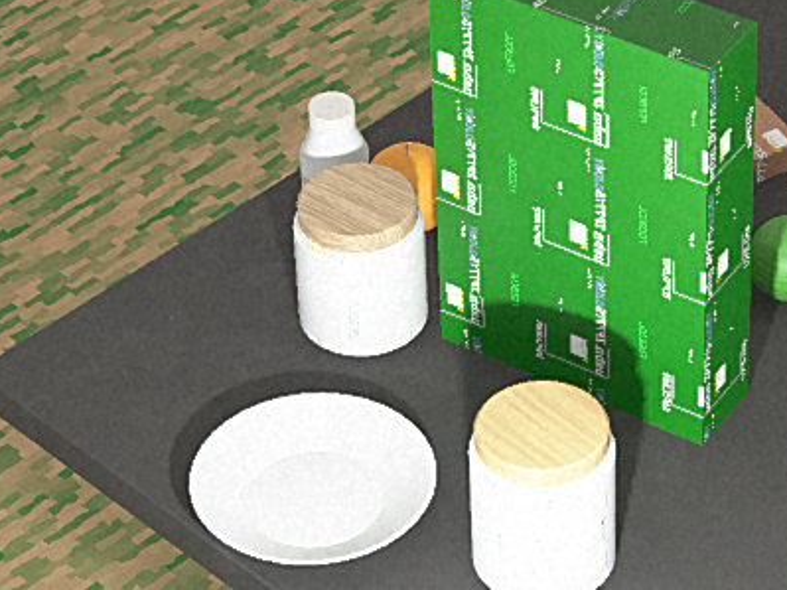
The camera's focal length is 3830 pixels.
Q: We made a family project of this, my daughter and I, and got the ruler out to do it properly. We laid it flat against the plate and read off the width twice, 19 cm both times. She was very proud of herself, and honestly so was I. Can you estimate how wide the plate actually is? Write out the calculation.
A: Real size ~ 19.0 cm, as given
Answer: 19.0 cm
